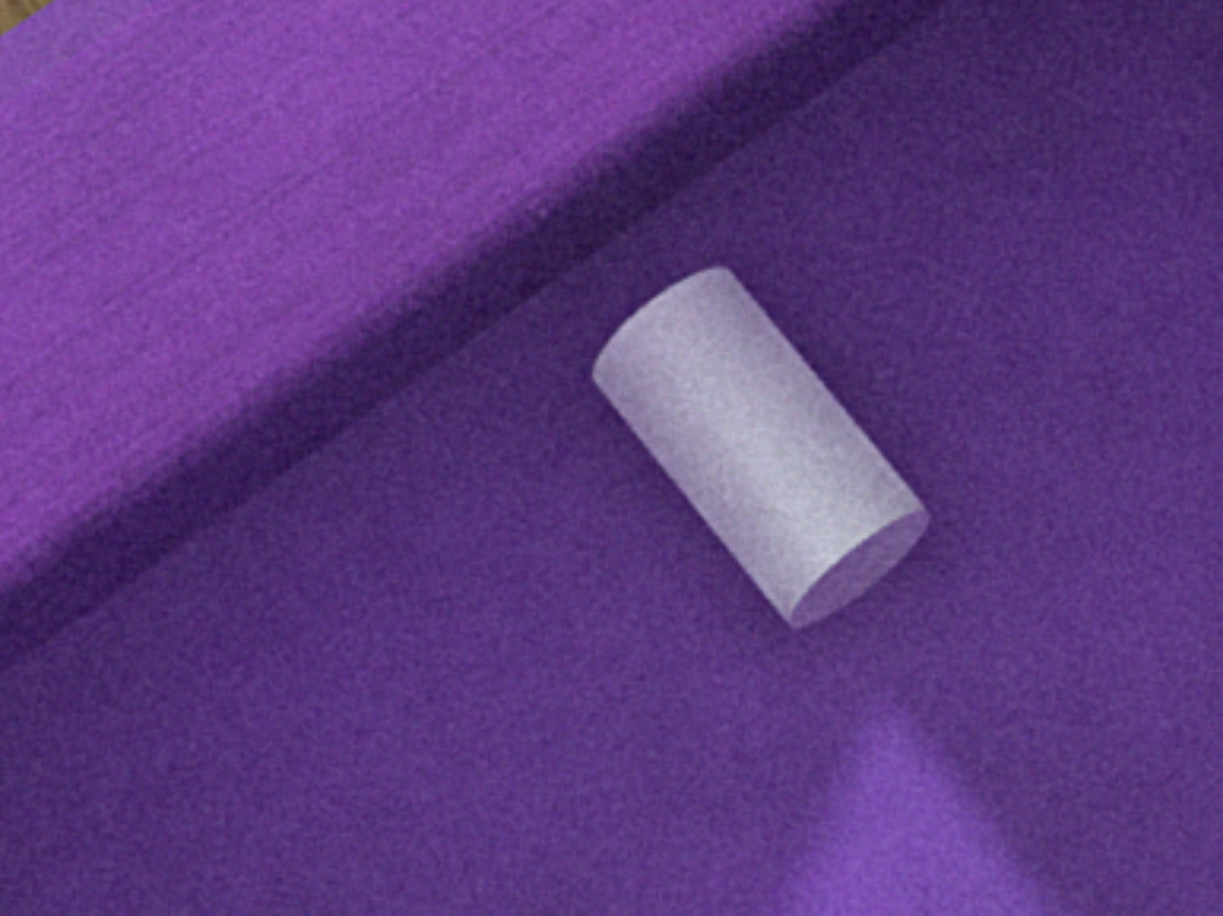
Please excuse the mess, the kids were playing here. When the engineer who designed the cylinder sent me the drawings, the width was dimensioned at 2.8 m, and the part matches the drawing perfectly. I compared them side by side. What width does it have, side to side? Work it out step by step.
2.8 m can't be right, so I'll go by the picture.
Depth ≈ 57.0 cm
Edges: (692, 497), (826, 390)
Span in pixels = sqrt((826 - 692)^2 + (497 - 390)^2) = 171 px
Focal length ≈ 3450 px
True span = depth * span in pixels / focal length = 57.0 * 171 / 3450 = 2.8 cm
